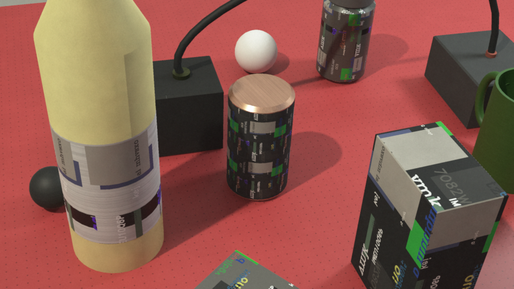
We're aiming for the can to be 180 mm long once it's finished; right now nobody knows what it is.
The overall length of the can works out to 133 mm.
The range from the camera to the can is 658 mm.
